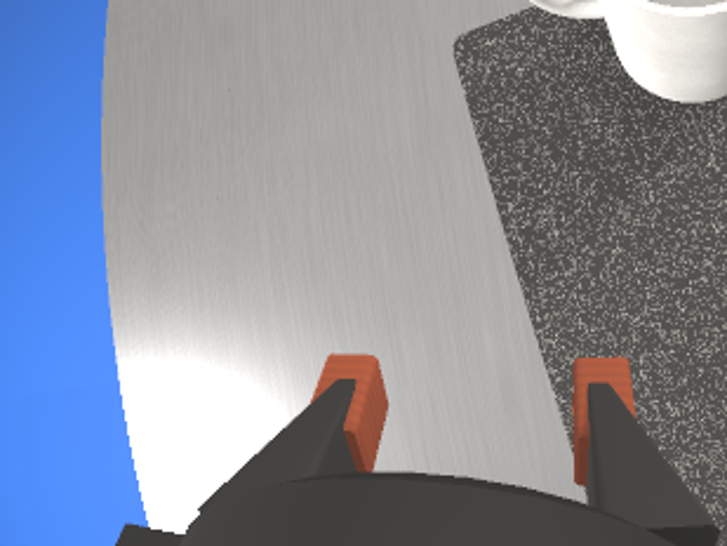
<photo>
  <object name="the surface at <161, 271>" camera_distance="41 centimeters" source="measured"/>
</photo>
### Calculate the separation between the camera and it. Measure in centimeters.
41

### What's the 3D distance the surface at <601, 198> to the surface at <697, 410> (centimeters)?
10.6

